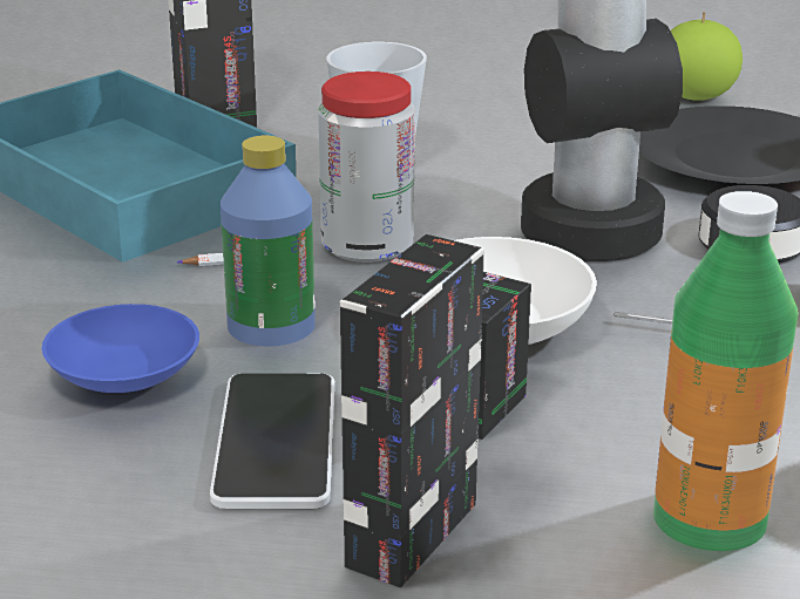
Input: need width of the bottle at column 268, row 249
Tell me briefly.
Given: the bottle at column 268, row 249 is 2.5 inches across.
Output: 2.5 inches
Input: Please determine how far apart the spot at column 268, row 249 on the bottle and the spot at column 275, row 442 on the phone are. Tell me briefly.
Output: 6.1 inches
